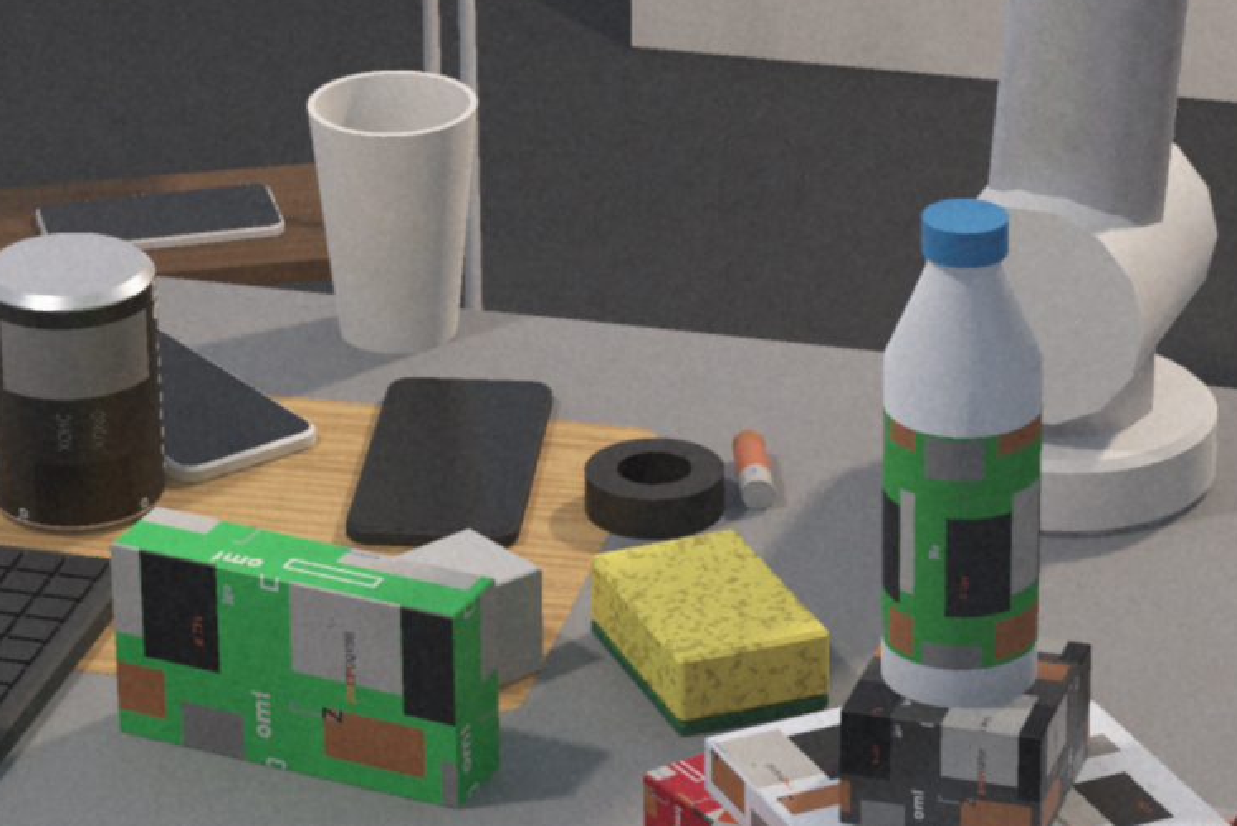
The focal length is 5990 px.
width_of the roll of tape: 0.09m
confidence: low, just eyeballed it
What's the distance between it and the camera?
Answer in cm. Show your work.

Real span ≈ 5.9 cm
Edges: (584, 488), (723, 488)
Span in pixels = 723 − 584 = 139 px
Depth = focal length × real span ÷ span in pixels = 5990 × 5.9 ÷ 139 = 254.3 cm
